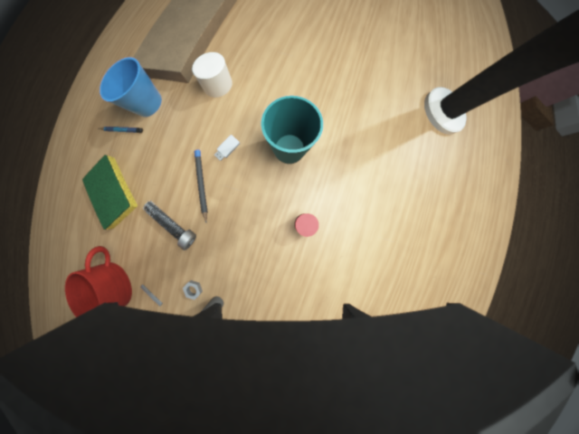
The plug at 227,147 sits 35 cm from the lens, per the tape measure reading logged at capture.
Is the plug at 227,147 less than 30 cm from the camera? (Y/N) N
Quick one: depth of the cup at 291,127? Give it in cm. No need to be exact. 33 cm
